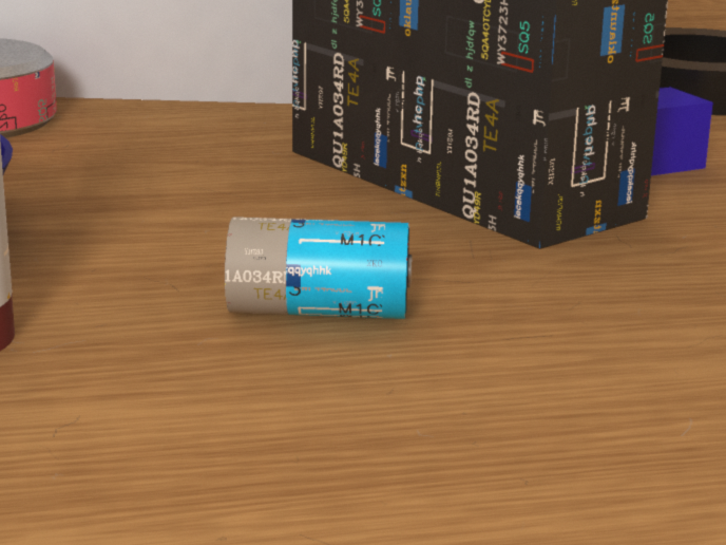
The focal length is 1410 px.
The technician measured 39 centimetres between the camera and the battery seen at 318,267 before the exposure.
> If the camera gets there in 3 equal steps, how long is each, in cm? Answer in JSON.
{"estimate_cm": 13}
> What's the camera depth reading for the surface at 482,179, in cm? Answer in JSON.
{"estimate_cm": 47.5}
